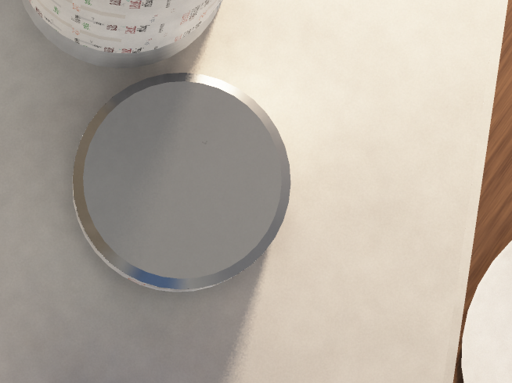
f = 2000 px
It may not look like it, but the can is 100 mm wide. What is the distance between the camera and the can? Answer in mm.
909
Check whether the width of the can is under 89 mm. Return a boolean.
False
